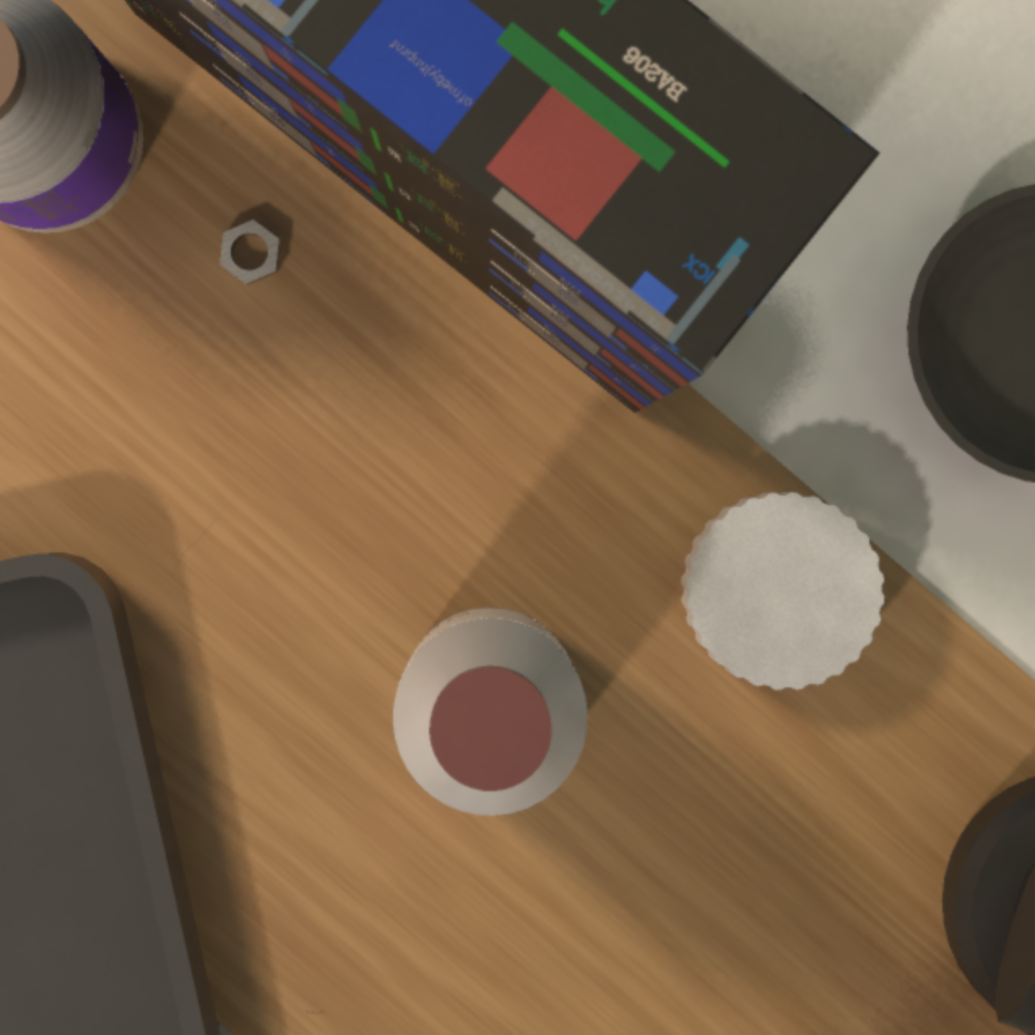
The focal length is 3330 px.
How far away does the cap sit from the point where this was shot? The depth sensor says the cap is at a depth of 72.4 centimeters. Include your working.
Depth ≈ 72.4 cm (given)
There's nothing to calculate: the depth is 72.4 cm.
